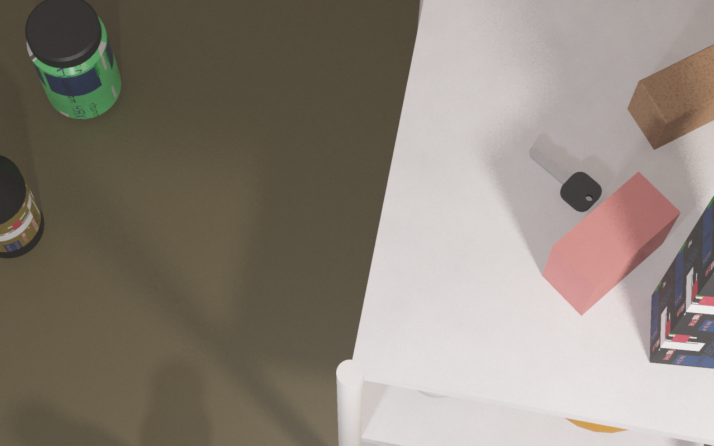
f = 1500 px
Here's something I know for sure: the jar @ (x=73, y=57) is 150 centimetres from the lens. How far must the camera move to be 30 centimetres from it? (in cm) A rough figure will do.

120 centimetres

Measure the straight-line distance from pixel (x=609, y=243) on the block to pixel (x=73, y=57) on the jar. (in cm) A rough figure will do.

67 centimetres

